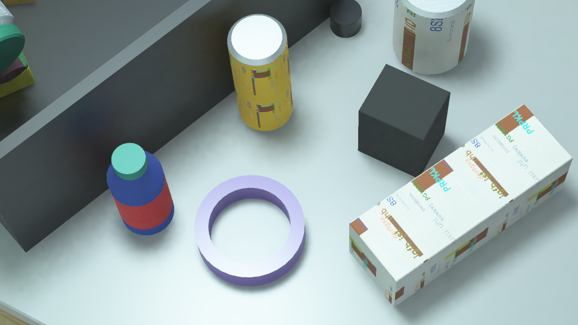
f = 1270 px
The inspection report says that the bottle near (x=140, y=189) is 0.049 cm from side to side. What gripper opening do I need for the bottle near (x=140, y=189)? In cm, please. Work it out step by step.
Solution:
0.049 cm can't be right, so I'll go by the picture.
Depth ≈ 112.4 cm
Edges: (114, 199), (165, 178)
Size in pixels = √((165 - 114)² + (199 - 178)²) = 55 px
True size = depth × size in pixels / focal length = 112.4 × 55 / 1270 = 4.9 cm
